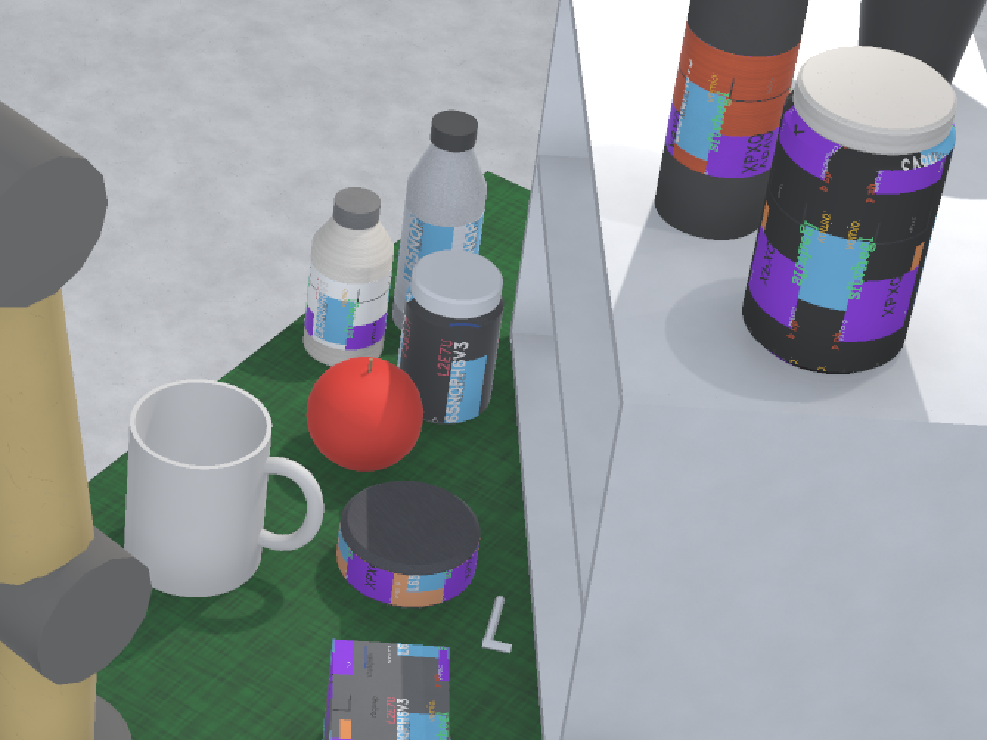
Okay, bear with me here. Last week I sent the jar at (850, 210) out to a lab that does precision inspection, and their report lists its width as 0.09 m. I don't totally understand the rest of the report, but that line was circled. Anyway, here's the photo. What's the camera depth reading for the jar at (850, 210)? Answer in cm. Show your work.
True size = 9.0 cm (given)
Endpoints: (765, 189), (931, 230)
Size in pixels = √((931 − 765)² + (230 − 189)²) = 171 px
Focal length ≈ 2840 px
Depth = focal length × true size ÷ size in pixels = 2840 × 9.0 ÷ 171 = 149.5 cm
